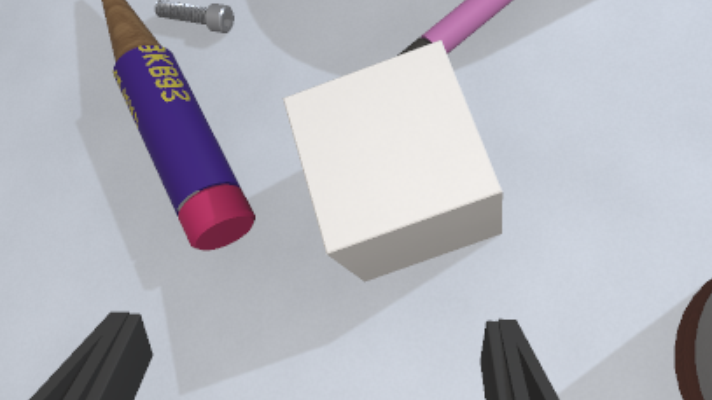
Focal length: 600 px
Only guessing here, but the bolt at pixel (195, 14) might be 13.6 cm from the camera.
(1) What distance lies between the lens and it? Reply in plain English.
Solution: The bolt at pixel (195, 14) has a depth from the camera of 17.2 cm.
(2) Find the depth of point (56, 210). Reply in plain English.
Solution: Point (56, 210) has a depth from the camera of 17 cm.
